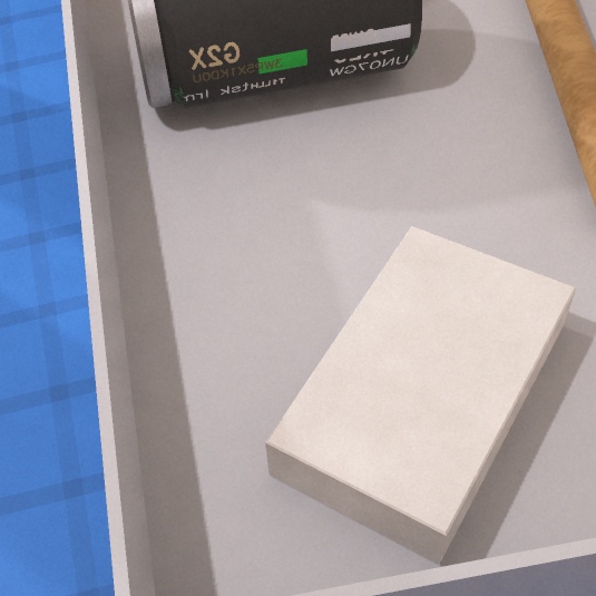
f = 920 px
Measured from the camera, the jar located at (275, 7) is 0.466 metres away.
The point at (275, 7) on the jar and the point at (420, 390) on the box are 0.216 metres apart.
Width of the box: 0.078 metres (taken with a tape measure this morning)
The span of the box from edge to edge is 0.078 metres.
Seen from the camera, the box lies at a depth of 0.37 metres.
